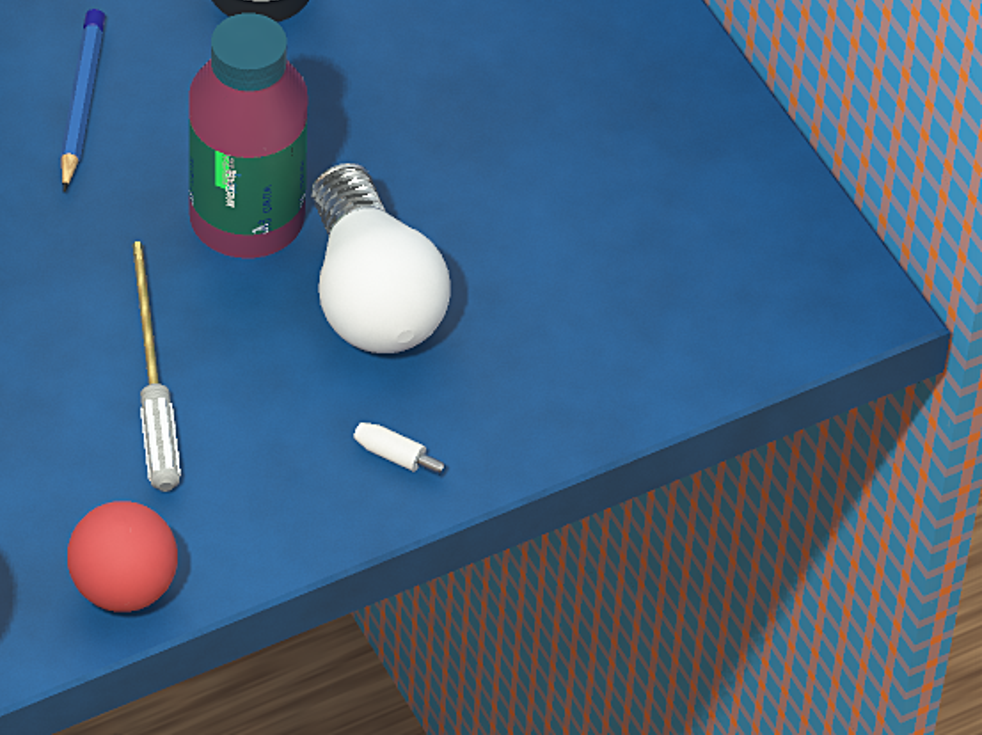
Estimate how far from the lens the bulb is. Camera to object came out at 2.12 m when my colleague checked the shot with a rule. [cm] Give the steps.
Depth ≈ 212.0 cm (from the question)
No estimate is needed, so the answer is 212.0 cm.
